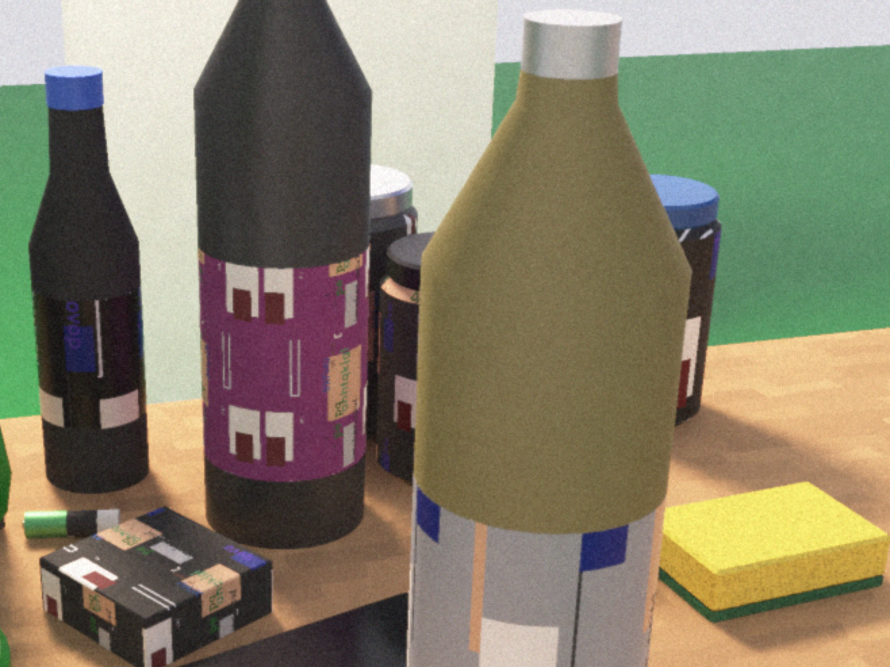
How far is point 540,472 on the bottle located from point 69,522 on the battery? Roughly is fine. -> 38cm.
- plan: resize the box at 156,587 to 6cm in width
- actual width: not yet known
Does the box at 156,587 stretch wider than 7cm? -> Yes.
